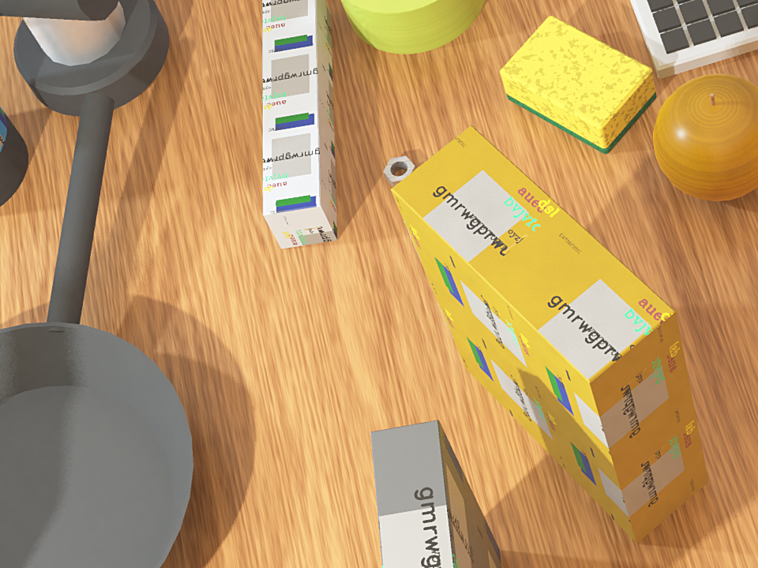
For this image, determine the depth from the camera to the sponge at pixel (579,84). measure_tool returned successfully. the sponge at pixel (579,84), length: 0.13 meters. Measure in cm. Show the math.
True size = 13.0 cm (given)
Edges: (519, 49), (638, 117)
Size in the image = √((638 - 519)² + (117 - 49)²) = 137 px
Focal length ≈ 1840 px
Depth = focal length · true size / size in the image = 1840 · 13.0 / 137 = 174.6 cm
